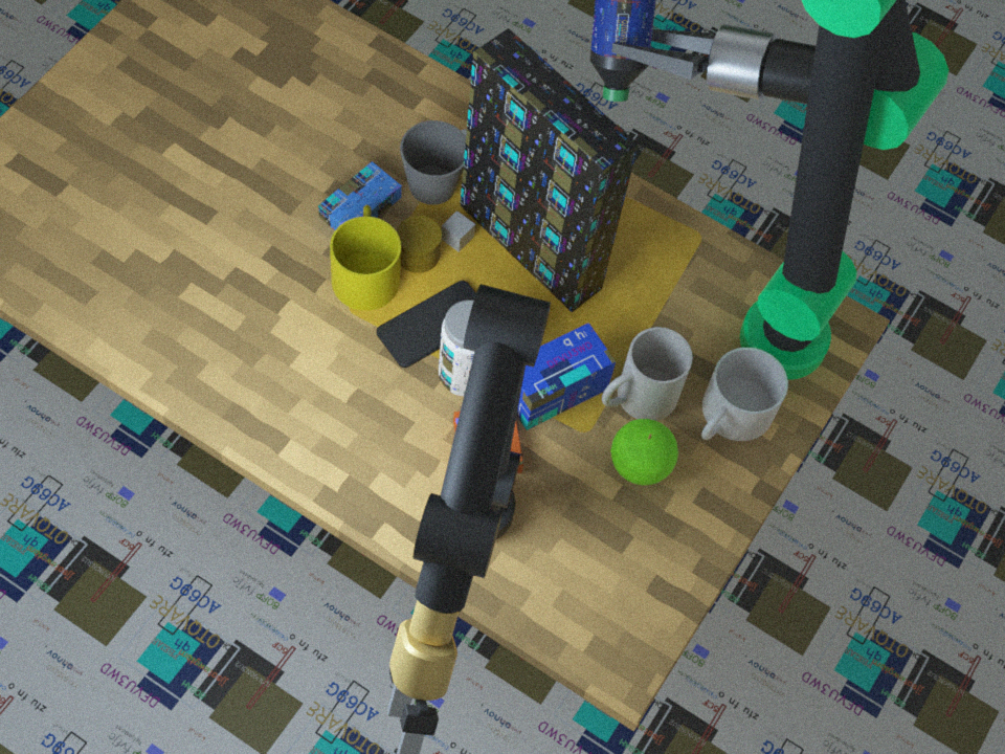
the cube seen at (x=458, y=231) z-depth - 209 centimeters
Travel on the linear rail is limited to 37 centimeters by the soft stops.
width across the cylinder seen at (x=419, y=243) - 5 centimeters
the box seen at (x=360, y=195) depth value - 211 centimeters
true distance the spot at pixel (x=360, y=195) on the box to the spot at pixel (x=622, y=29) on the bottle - 48 centimeters
